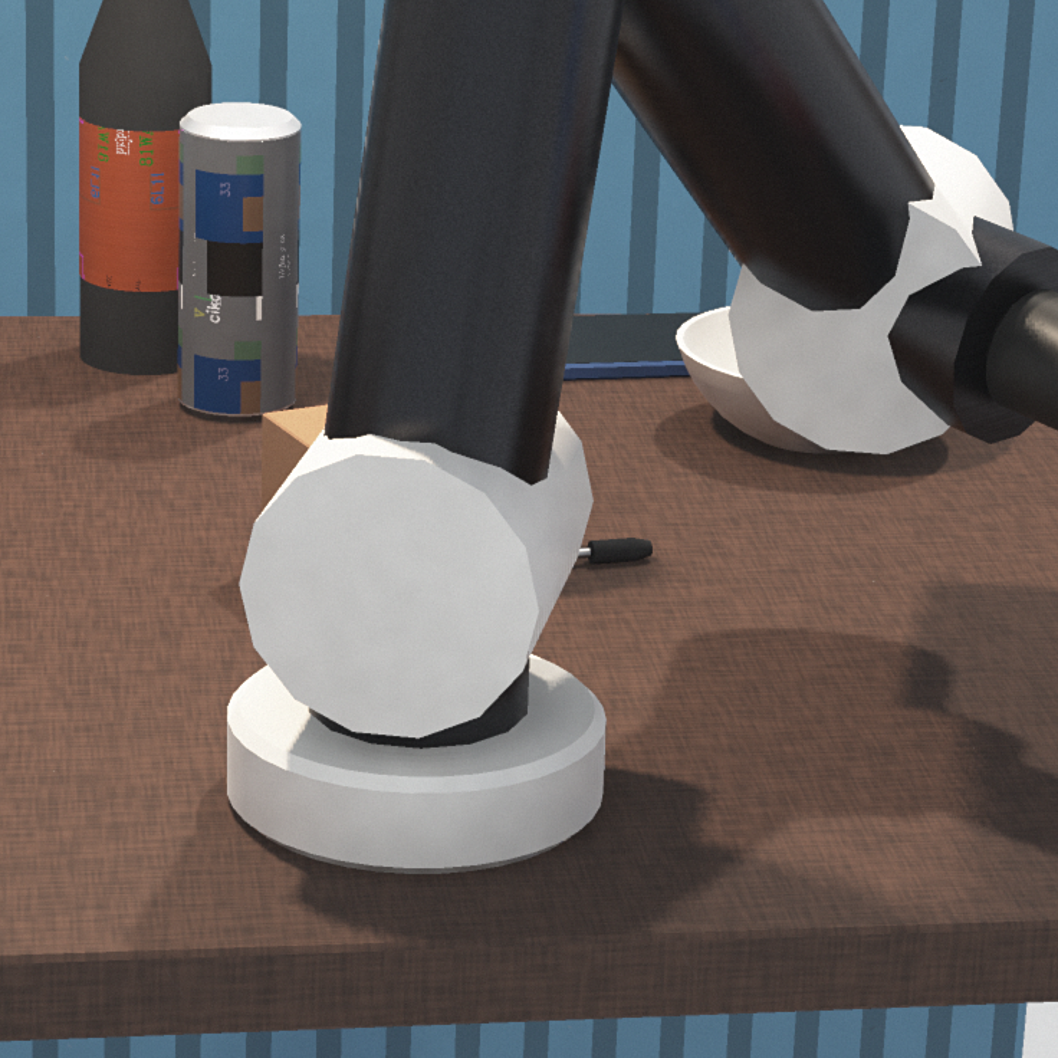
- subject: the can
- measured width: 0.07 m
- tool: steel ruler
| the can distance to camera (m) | 2.18 |
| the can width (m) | 0.07 |
